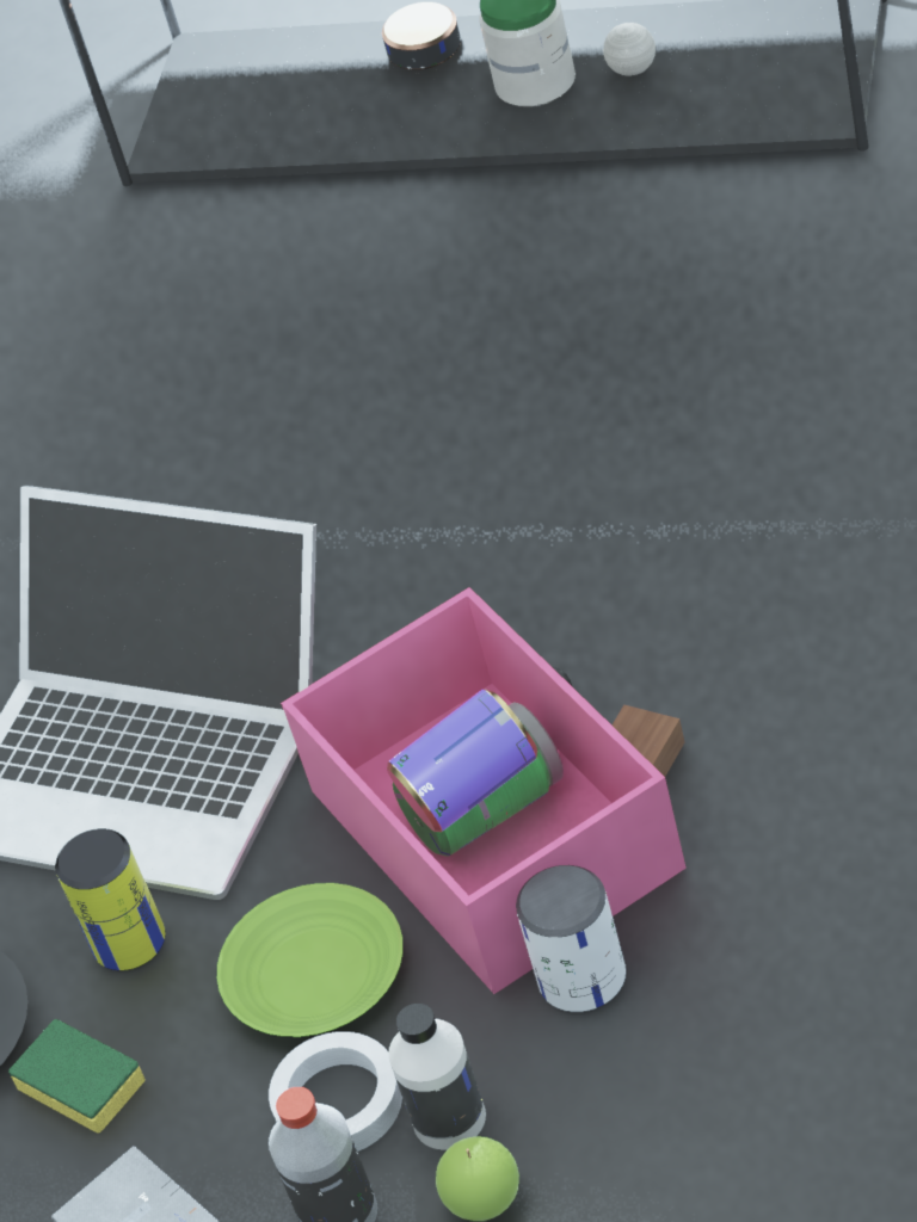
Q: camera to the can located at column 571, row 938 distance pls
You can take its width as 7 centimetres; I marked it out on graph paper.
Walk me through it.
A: Real size = 7.0 cm (given)
Edges: (528, 951), (614, 925)
Size in pixels = sqrt((614 - 528)**2 + (951 - 925)**2) = 90 px
Focal length ~ 3220 px
Distance from the camera = focal length * real size / size in pixels = 3220 * 7.0 / 90 = 250.4 cm
